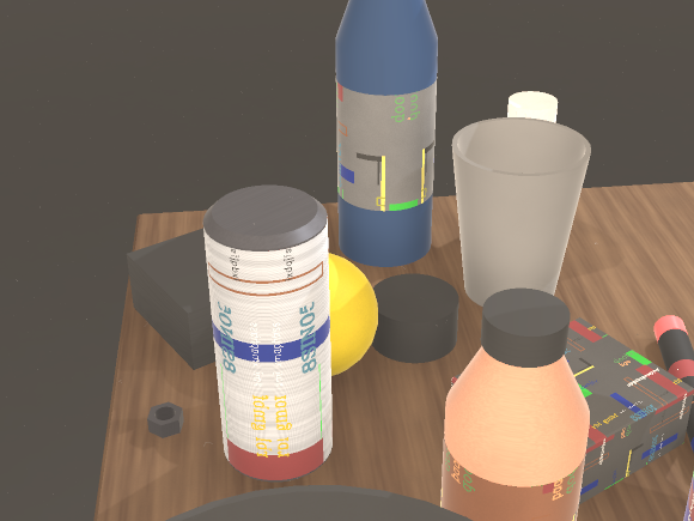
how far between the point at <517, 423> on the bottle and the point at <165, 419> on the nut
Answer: The distance is about 23 centimeters.
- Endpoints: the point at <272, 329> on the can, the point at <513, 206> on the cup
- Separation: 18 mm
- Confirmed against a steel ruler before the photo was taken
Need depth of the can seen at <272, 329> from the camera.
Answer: It's about 45 centimeters away.
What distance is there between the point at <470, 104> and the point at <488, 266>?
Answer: About 243 centimeters.
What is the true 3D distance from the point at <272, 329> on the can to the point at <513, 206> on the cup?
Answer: Roughly 18 centimeters. The 18 mm figure must have the wrong number or unit.
